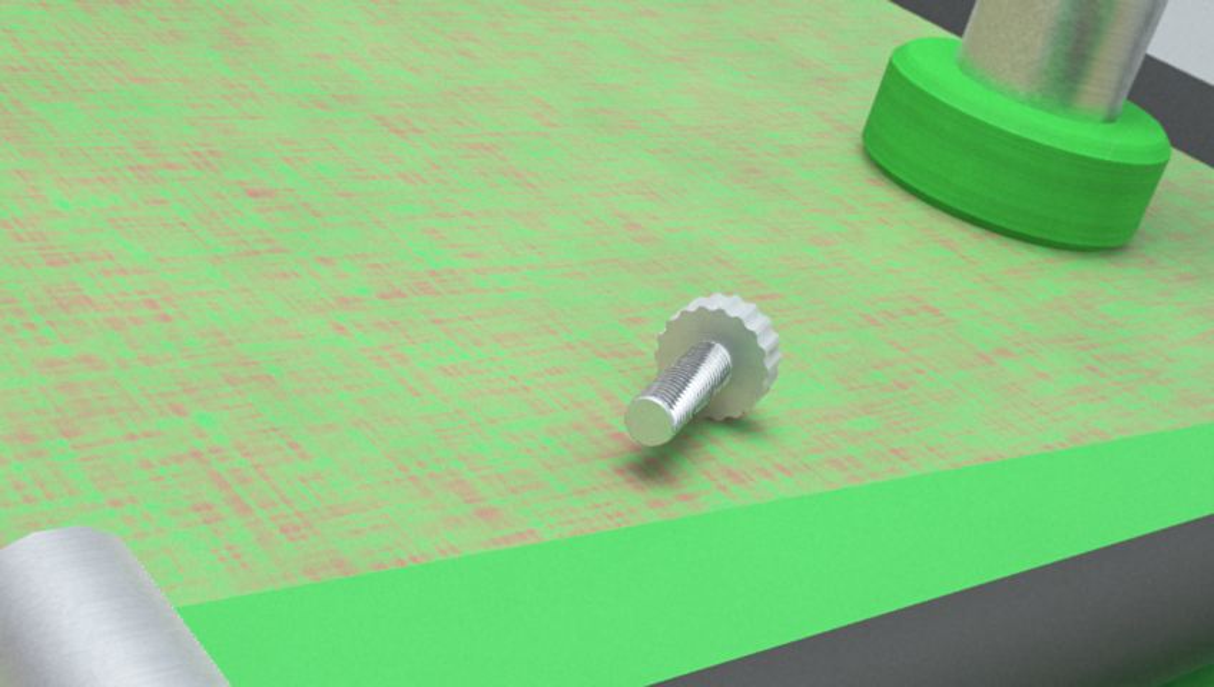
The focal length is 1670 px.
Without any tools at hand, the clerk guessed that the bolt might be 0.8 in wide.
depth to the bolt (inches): 12.6
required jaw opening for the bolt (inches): 0.9
